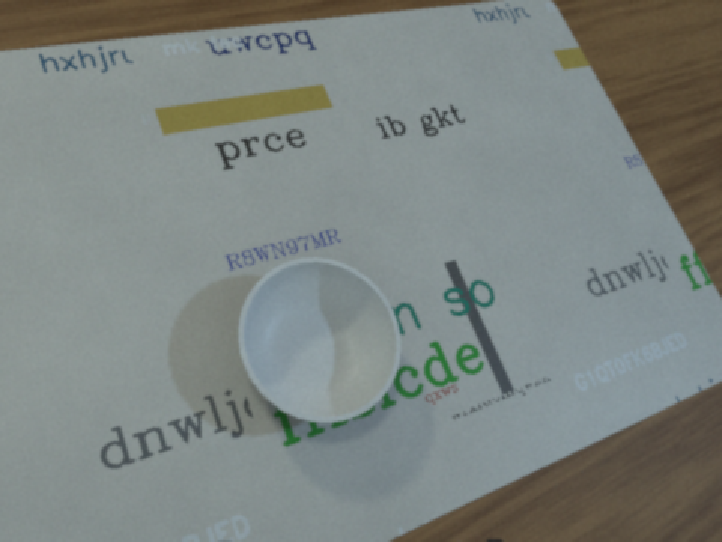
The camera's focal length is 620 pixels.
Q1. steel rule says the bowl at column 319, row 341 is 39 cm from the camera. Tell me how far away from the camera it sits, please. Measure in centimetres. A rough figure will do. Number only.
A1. 39

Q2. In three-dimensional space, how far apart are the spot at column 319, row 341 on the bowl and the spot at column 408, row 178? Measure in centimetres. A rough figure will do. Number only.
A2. 15

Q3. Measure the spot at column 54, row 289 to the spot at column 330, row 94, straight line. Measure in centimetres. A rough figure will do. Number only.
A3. 24

